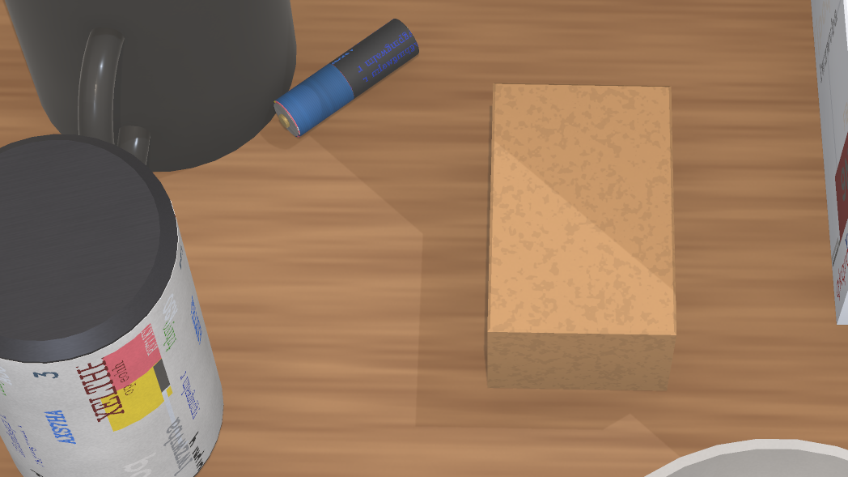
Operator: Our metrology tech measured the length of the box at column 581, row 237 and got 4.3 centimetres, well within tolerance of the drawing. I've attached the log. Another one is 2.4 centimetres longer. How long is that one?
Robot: 6.7 centimetres
